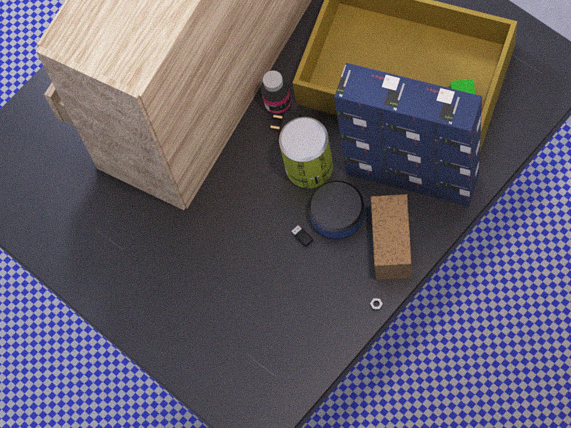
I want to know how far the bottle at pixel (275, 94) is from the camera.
Its depth is about 2.38 m.
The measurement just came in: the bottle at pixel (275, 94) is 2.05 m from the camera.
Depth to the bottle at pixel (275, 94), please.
2.05 m from the camera.
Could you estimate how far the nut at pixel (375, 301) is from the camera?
The camera is 1.98 m from the nut at pixel (375, 301).
